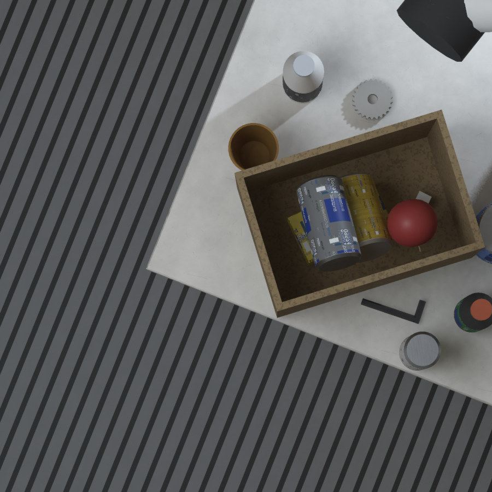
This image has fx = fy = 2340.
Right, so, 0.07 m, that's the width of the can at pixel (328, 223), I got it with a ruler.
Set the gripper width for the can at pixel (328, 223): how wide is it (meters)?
0.07 m
